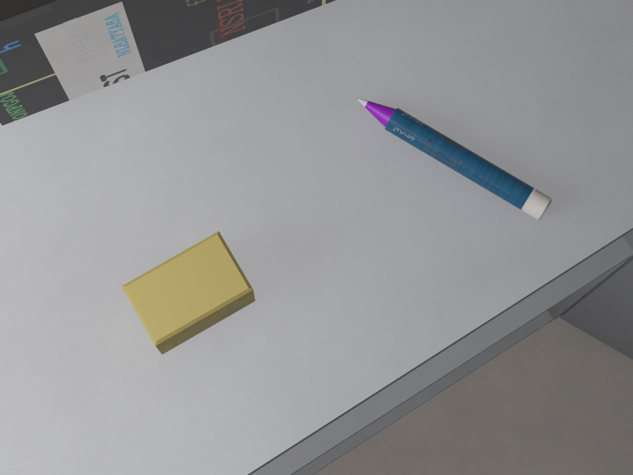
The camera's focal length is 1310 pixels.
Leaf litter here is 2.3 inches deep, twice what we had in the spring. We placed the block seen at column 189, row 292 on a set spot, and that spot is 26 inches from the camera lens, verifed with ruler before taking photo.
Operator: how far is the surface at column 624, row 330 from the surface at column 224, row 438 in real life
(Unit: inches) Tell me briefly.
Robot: Straight line: 28.4 inches.
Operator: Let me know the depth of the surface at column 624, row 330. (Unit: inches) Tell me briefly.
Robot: That's 51.6 inches.
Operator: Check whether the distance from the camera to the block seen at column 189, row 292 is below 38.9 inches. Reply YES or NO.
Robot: YES.
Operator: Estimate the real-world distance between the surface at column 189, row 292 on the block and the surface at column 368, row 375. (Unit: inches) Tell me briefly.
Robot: It comes to 4.2 inches.
